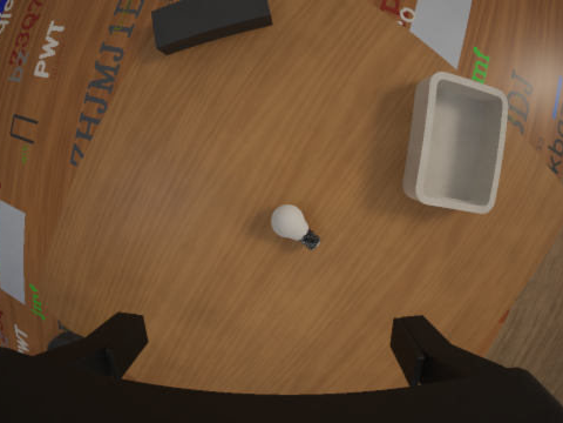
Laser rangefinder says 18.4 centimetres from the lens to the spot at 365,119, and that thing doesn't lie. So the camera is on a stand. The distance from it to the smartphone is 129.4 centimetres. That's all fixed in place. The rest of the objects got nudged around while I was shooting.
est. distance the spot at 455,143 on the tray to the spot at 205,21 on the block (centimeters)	17
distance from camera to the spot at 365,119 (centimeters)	18.4
